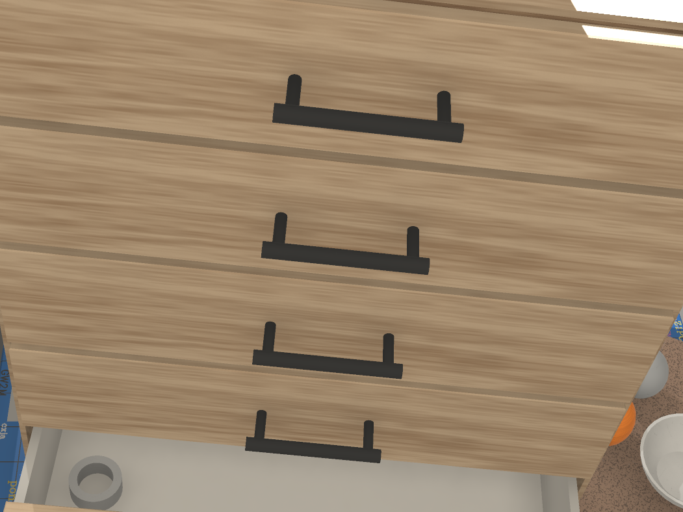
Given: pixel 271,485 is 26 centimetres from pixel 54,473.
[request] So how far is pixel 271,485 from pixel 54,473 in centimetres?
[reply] 26 centimetres
